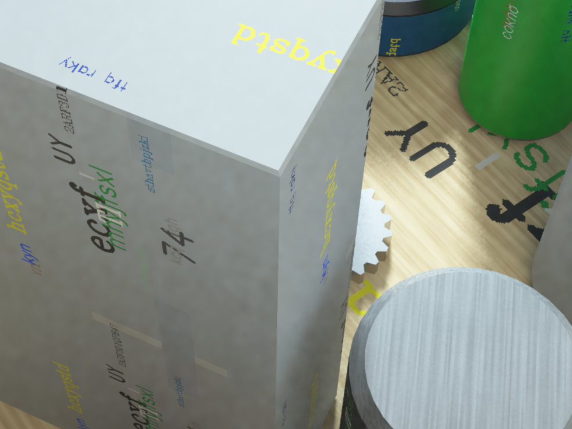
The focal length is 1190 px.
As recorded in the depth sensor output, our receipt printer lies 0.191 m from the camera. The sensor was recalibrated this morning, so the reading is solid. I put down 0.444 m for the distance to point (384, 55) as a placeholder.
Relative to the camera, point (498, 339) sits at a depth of 0.326 m.
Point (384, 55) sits 0.534 m from the camera.
